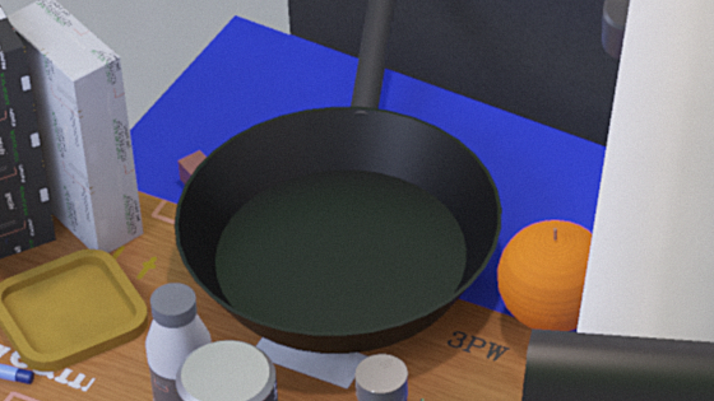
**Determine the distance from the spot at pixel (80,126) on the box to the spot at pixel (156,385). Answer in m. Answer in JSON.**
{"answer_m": 0.21}

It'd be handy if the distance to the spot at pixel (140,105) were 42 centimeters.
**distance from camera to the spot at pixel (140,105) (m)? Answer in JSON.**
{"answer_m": 3.49}

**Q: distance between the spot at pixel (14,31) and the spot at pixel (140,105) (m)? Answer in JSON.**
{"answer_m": 1.4}

